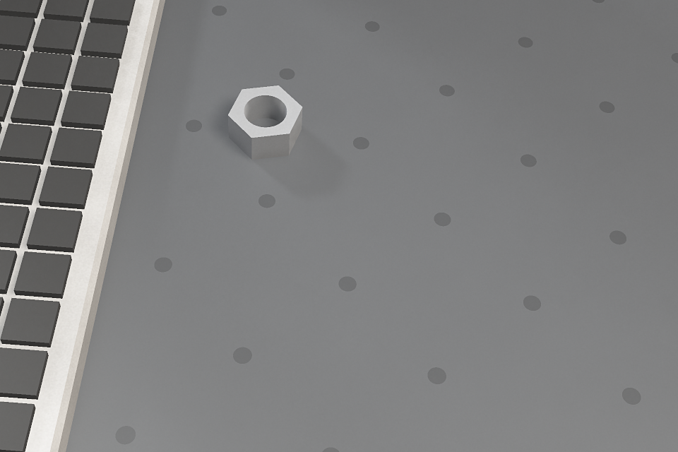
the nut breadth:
29 millimetres.
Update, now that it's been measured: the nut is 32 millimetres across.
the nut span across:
32 millimetres.
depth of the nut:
477 millimetres.
